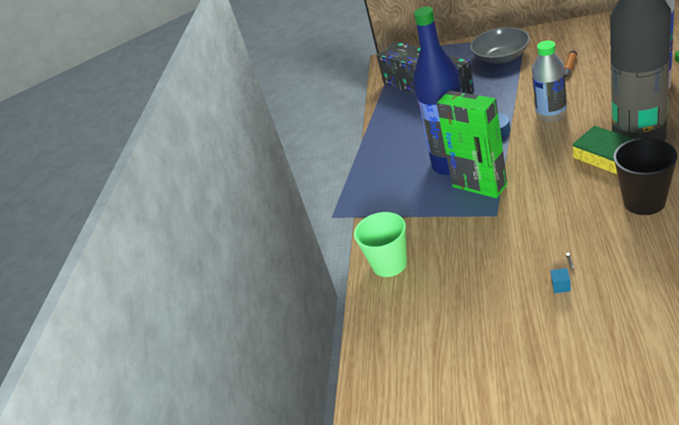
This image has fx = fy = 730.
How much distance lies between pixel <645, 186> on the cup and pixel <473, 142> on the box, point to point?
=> 0.267 m.
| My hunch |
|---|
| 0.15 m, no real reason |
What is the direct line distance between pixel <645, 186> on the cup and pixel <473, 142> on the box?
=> 0.267 m.
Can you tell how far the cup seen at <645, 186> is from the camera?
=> 1.062 m.
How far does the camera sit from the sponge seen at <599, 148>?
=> 1.206 m.
